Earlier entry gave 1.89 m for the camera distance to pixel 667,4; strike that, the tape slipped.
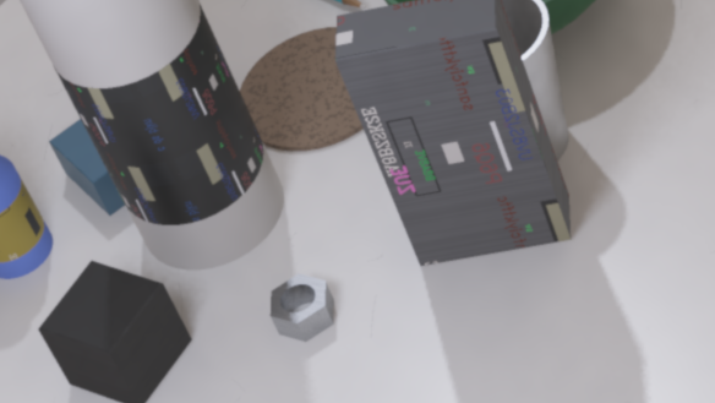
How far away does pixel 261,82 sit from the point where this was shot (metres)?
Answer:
About 1.73 m
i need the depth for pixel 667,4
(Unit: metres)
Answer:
About 1.68 m
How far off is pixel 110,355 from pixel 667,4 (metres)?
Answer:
About 0.4 m
